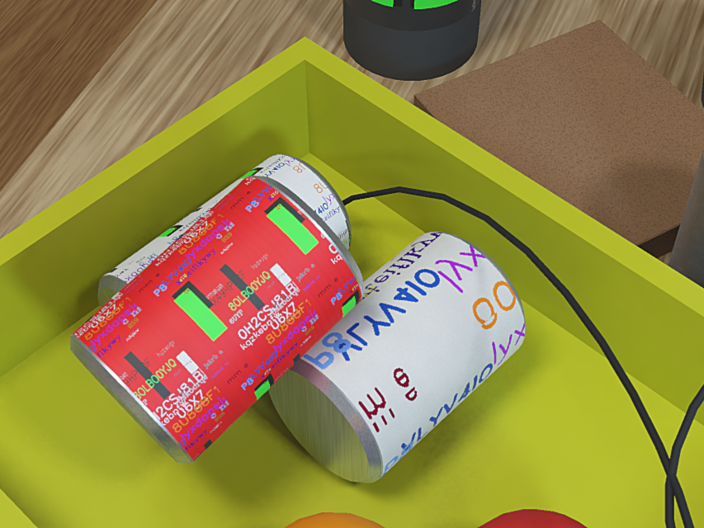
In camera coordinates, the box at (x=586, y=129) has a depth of 69.4 cm.
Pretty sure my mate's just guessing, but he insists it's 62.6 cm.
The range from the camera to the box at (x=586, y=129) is 69.4 cm.
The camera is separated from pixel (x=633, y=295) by 57 cm.
